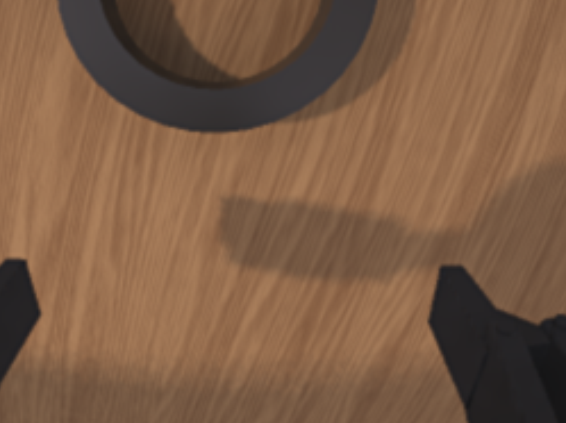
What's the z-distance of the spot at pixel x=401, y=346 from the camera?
224 millimeters
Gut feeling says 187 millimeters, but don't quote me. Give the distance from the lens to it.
224 millimeters
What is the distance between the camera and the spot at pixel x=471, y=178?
196 millimeters
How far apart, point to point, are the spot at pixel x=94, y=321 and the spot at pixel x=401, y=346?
144 millimeters
